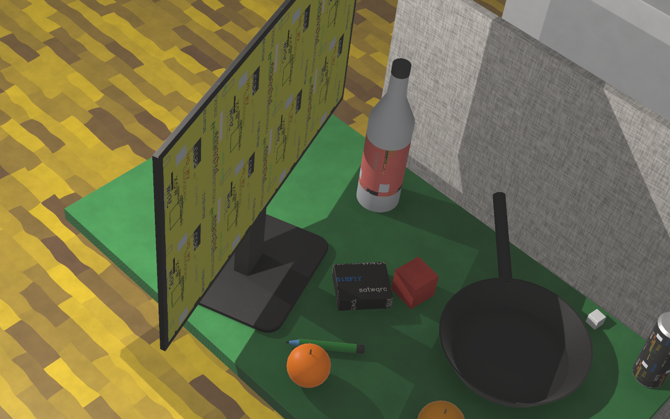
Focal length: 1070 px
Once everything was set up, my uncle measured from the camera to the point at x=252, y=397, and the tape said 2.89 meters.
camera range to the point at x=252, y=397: 2.89 meters
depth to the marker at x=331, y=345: 1.81 meters
